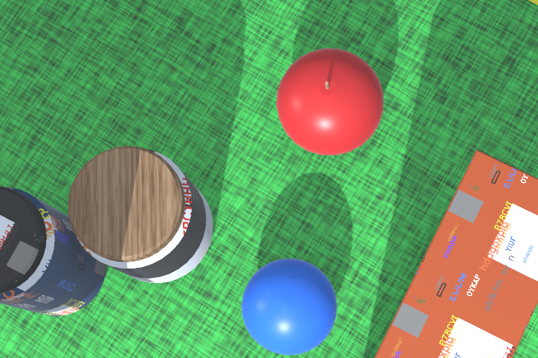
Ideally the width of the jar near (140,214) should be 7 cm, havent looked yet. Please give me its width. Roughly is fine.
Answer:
8 cm
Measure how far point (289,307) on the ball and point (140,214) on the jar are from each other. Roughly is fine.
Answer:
12 cm
